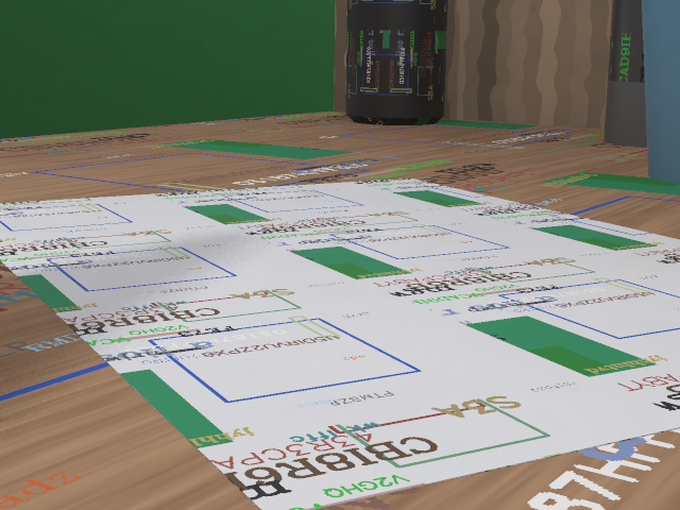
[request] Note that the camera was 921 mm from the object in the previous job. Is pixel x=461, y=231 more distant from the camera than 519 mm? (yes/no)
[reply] No
